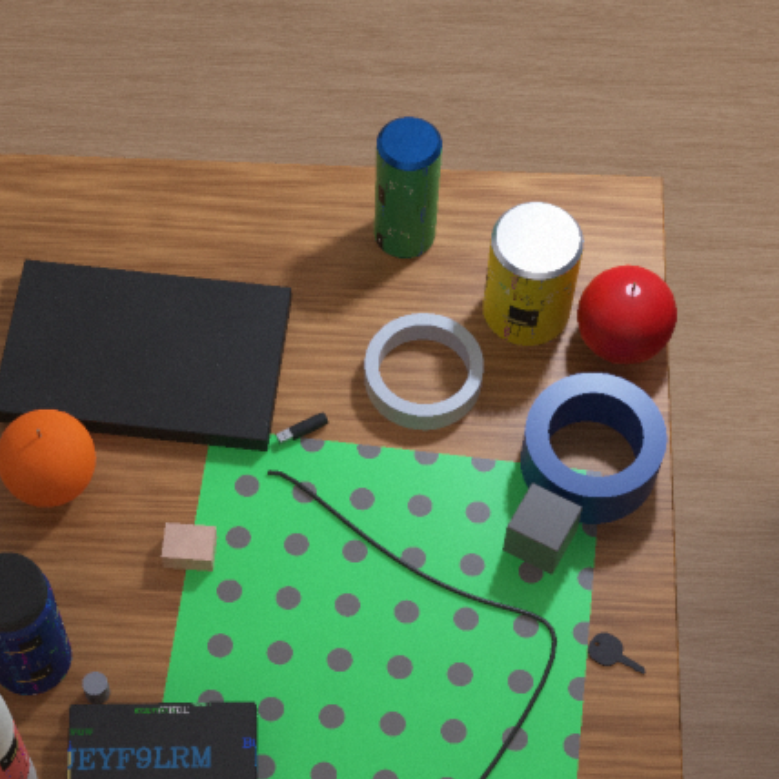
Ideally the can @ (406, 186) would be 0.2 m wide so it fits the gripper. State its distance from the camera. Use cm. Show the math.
True size ≈ 5.0 cm
Edges: (376, 185), (438, 189)
Size in pixels = √((438 − 376)² + (189 − 185)²) = 62 px
Focal length ≈ 1930 px
Distance from the camera = focal length × true size / size in pixels = 1930 × 5.0 / 62 = 155.6 cm
